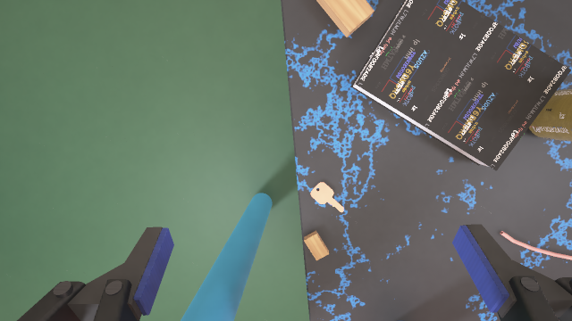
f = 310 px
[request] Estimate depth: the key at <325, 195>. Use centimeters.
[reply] 37.4cm
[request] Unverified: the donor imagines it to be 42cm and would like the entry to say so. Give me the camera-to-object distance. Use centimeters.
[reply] 37.4cm
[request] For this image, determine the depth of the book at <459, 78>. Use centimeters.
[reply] 31.6cm
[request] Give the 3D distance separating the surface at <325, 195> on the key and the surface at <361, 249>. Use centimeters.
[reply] 8.3cm
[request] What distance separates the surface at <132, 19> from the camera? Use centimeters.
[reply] 122.7cm
